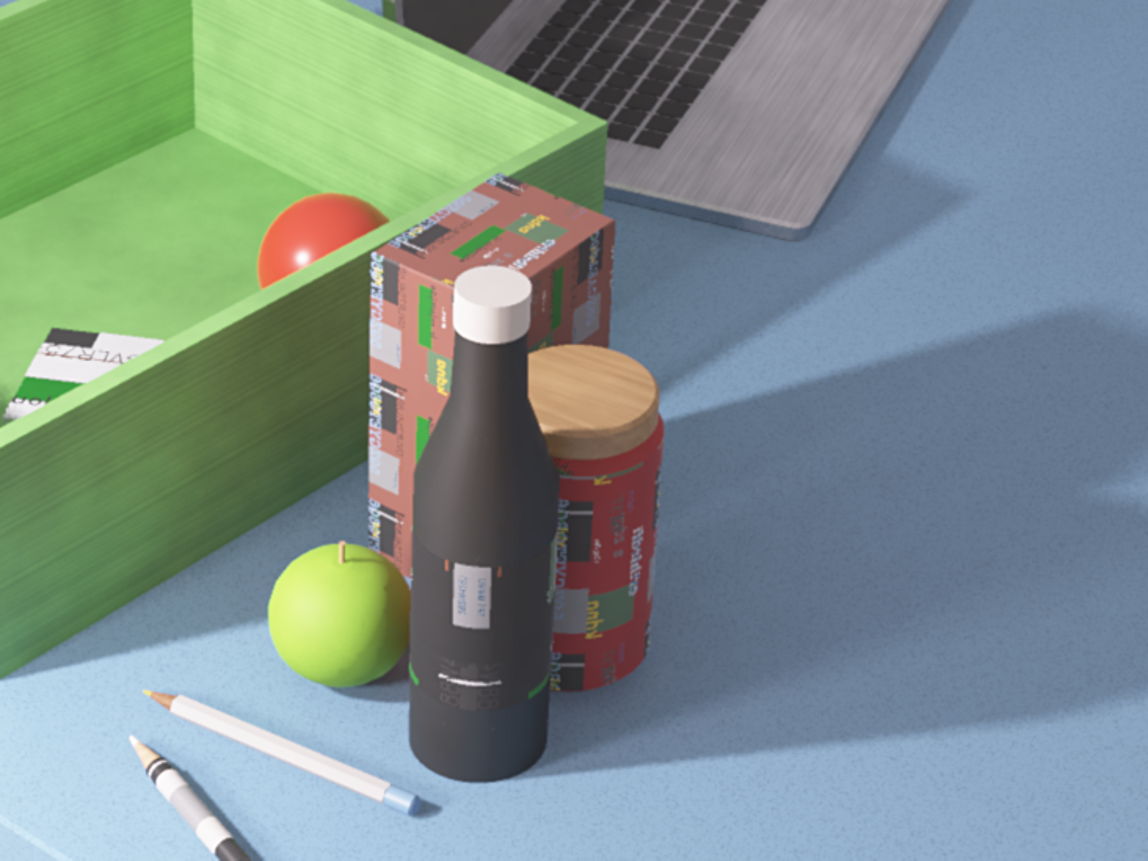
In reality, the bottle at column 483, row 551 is 0.06 m wide.
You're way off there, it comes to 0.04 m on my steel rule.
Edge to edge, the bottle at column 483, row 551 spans 0.04 m.
